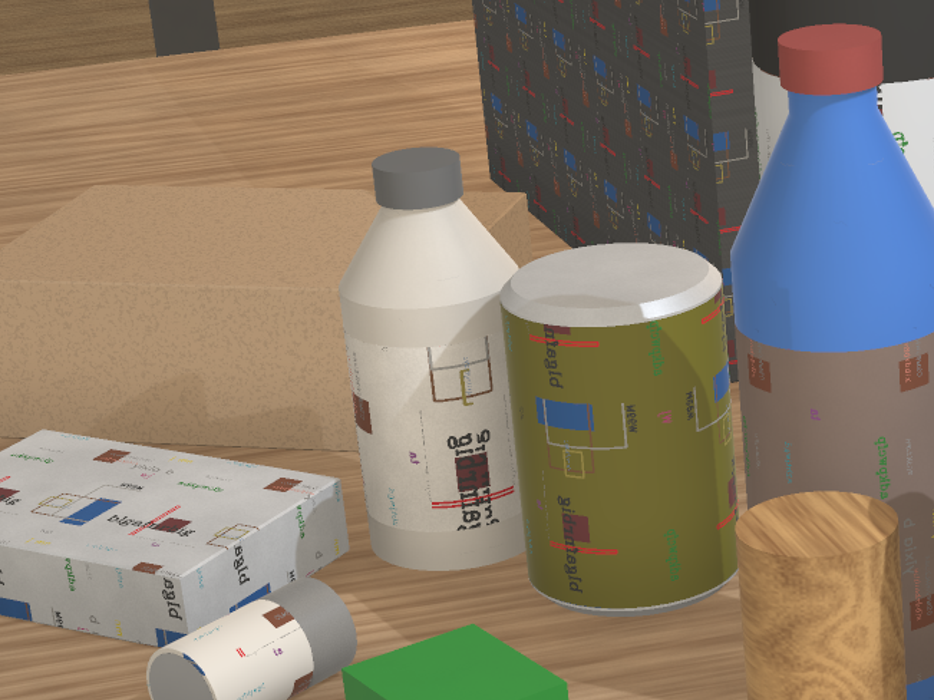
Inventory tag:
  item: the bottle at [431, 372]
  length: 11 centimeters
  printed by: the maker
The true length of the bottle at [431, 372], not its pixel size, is 11 centimeters.
